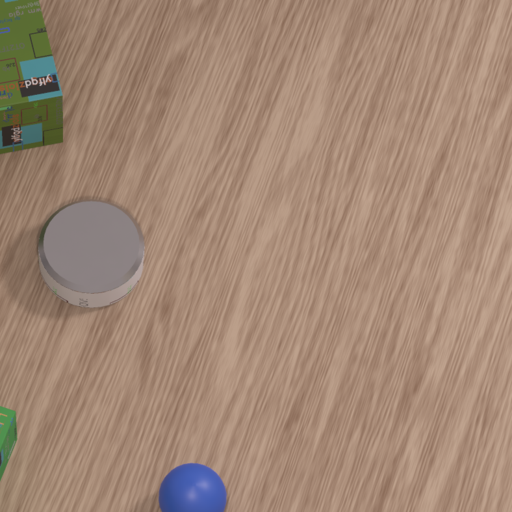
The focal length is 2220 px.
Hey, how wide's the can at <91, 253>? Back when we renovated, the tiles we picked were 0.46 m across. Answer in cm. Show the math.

Depth ≈ 176.8 cm
Endpoints: (38, 253), (143, 253)
Size in the image = 143 − 38 = 105 px
Actual size = depth × size in the image / focal length = 176.8 × 105 / 2220 = 8.4 cm
